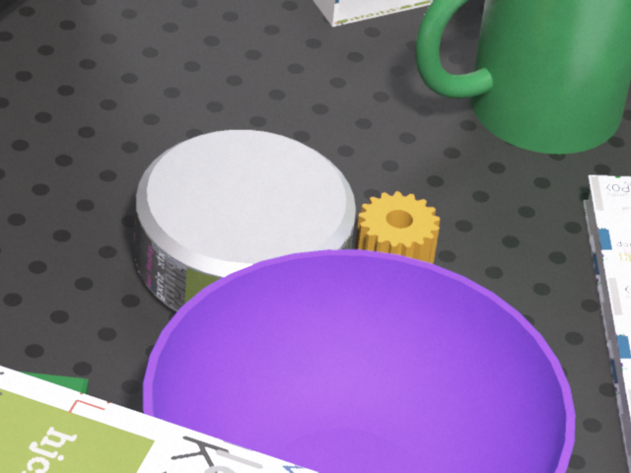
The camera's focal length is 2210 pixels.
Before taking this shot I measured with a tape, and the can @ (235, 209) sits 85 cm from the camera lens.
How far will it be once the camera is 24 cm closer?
61 cm
